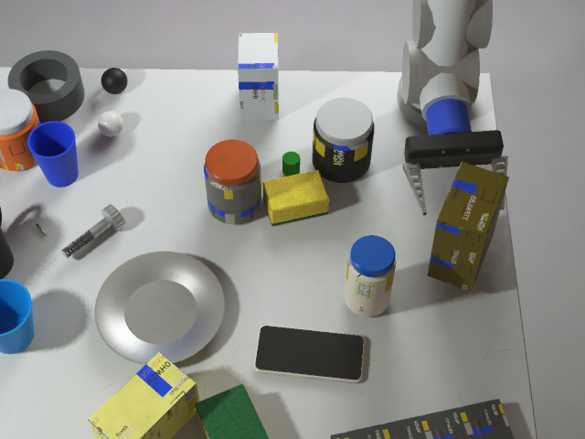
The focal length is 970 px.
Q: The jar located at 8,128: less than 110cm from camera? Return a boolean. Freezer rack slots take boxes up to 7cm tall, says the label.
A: false
